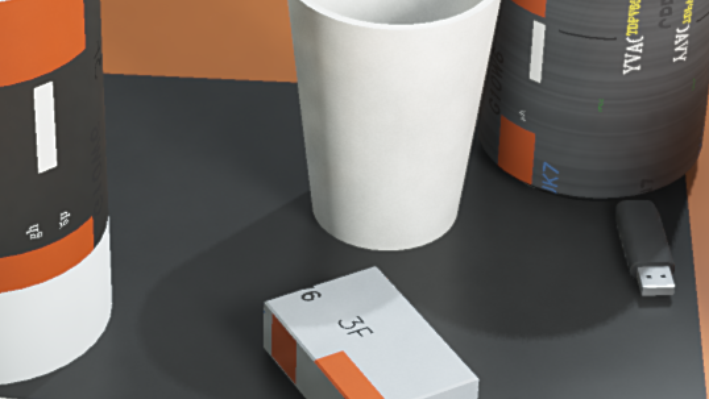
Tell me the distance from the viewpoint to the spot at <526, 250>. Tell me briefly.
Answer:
It's roughly 39 in from the lens.
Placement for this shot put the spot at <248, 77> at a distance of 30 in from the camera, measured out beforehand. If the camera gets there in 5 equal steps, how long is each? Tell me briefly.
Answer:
That comes to 6 in.
